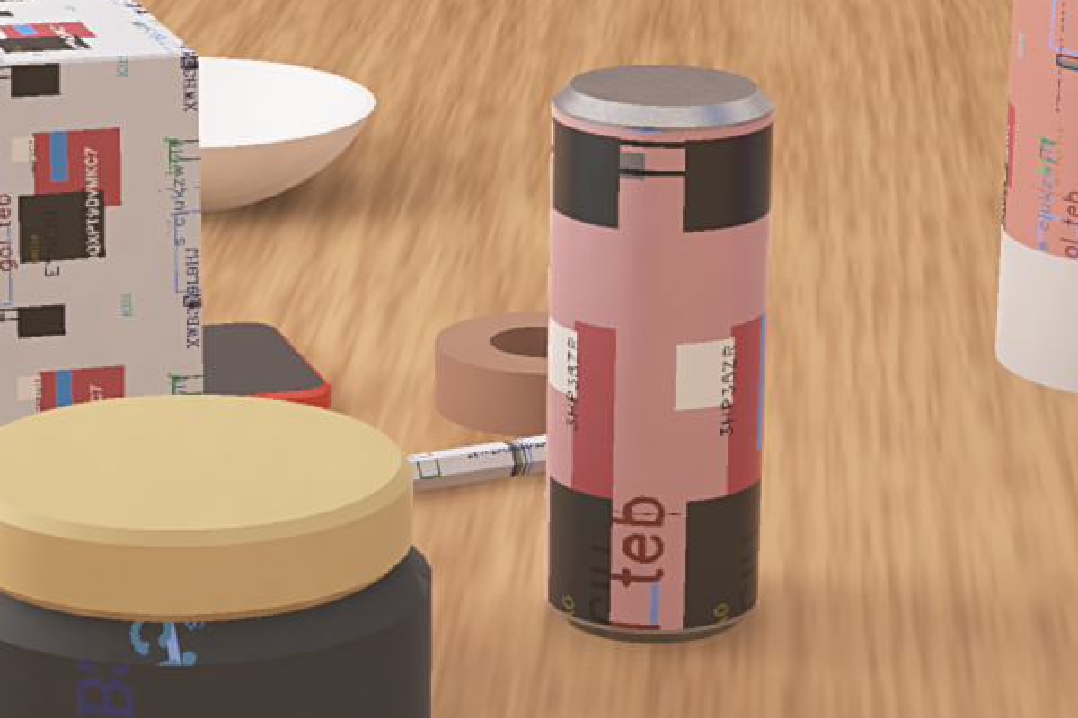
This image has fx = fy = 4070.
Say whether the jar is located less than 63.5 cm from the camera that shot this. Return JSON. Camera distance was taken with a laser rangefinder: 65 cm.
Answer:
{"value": false}
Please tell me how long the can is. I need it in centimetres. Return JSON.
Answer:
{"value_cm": 14.6}
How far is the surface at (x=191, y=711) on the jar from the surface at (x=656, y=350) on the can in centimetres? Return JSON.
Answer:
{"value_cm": 37}
